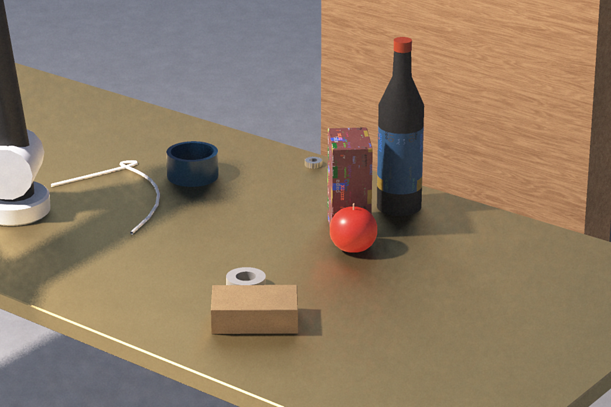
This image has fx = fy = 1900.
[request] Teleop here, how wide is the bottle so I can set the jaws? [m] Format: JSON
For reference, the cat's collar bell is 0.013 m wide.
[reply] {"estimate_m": 0.07}
